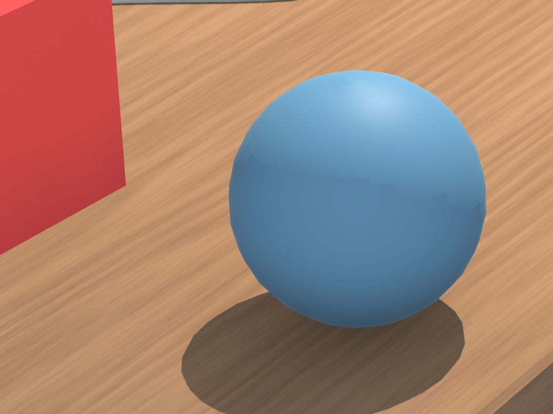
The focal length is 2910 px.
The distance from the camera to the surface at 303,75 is 101.1 cm.
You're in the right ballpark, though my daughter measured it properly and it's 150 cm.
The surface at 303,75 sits 150 cm from the camera.
